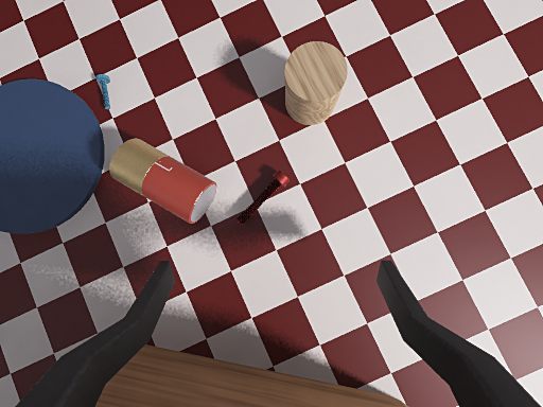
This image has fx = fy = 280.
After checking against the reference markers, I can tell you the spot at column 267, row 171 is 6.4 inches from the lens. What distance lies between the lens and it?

6.4 inches

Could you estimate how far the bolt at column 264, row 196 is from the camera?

6.1 inches

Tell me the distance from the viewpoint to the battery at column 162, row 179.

5.5 inches

